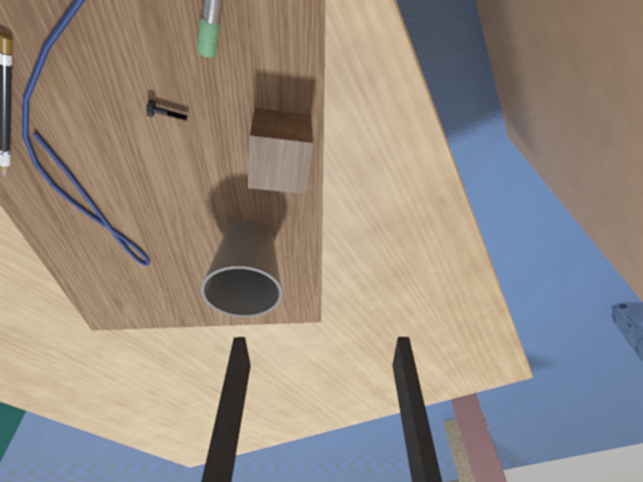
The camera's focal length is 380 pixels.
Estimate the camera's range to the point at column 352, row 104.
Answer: 33.9 cm
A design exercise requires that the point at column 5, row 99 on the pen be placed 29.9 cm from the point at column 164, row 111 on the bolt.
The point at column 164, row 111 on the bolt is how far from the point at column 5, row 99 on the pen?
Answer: 12.6 cm
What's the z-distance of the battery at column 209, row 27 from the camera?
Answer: 27.7 cm
